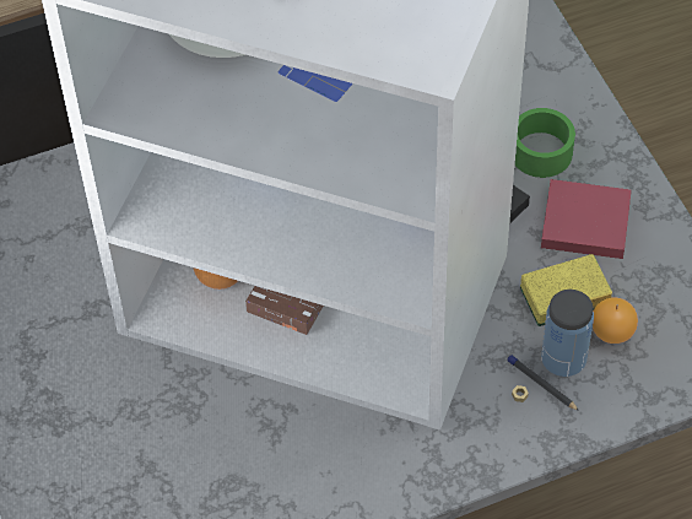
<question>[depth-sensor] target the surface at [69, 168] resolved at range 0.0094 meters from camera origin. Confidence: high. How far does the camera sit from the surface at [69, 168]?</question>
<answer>That 0.0094 meters doesn't fit this picture. I'd estimate 2.75 meters.</answer>
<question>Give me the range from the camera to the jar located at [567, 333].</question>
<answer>Approx. 2.43 meters</answer>
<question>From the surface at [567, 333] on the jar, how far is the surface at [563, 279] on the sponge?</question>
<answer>Approx. 0.16 meters</answer>
